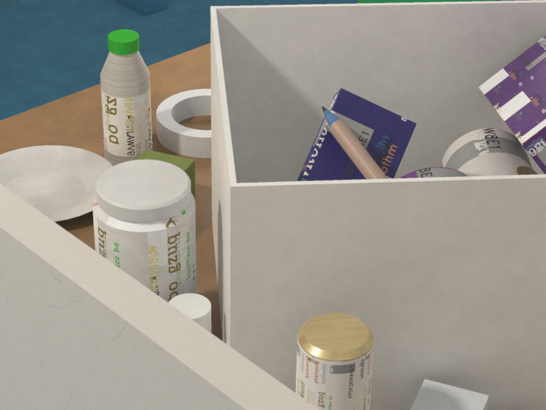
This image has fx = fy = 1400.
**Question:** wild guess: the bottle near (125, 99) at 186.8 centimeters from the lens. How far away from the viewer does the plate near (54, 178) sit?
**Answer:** roughly 138.5 centimeters

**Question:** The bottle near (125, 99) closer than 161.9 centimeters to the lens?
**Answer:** yes

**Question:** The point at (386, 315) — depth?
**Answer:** roughly 103.5 centimeters

